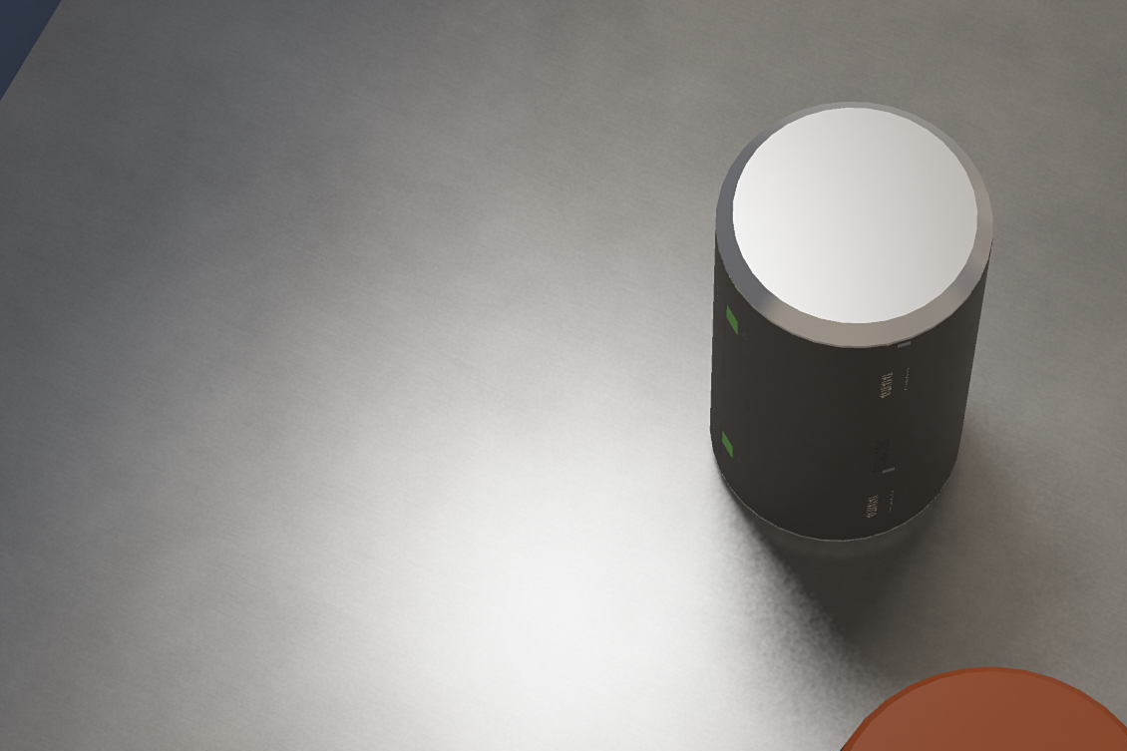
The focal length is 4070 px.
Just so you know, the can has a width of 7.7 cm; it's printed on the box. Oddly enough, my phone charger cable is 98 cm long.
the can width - 7.7 cm.
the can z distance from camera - 113.8 cm.
